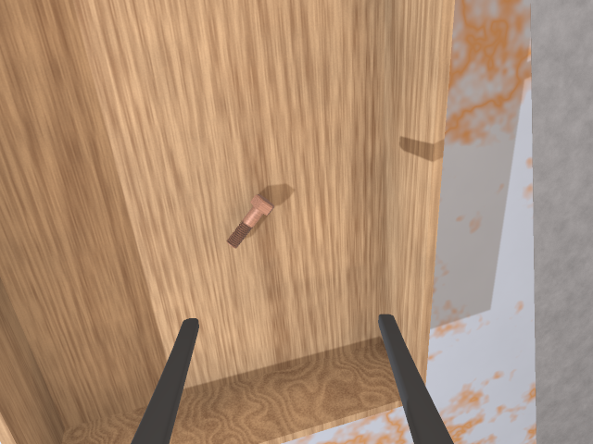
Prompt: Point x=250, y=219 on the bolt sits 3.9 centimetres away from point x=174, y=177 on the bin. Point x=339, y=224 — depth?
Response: The camera is separated from point x=339, y=224 by 23.5 centimetres.

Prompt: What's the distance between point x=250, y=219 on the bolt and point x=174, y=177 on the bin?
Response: Taking depth into account, point x=250, y=219 on the bolt and point x=174, y=177 on the bin are 3.9 centimetres apart.

